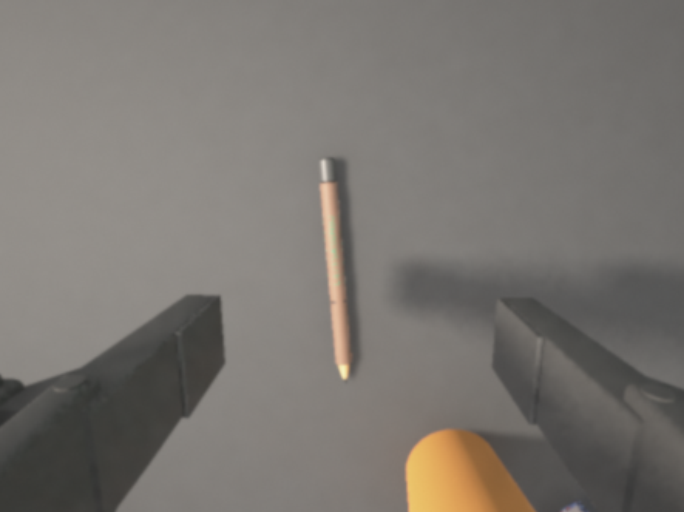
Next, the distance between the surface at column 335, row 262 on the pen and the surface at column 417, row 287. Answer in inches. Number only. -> 1.8
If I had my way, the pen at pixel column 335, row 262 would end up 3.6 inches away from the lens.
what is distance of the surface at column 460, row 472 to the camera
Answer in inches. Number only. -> 7.3
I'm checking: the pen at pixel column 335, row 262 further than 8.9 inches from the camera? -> No.
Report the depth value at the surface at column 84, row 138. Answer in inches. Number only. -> 7.3
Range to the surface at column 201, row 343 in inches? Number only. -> 4.2
